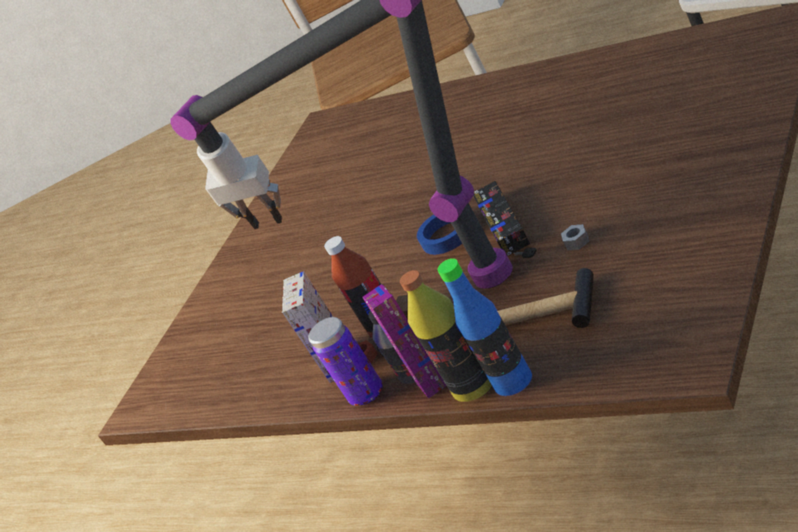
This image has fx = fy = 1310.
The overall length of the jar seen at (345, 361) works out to 0.15 meters.
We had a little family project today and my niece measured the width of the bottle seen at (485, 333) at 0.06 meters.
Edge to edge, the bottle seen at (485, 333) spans 0.06 meters.
